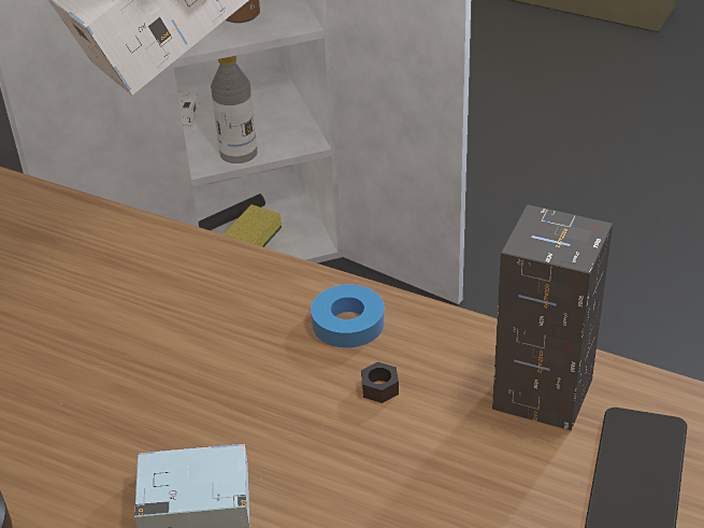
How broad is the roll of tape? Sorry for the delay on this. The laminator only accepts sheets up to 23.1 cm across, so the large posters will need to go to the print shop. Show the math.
Depth ≈ 119.7 cm
Edges: (312, 319), (383, 312)
Size in the image = √((383 - 312)² + (319 - 312)²) = 71 px
Focal length ≈ 1270 px
Real size = depth · size in the image / focal length = 119.7 · 71 / 1270 = 6.7 cm
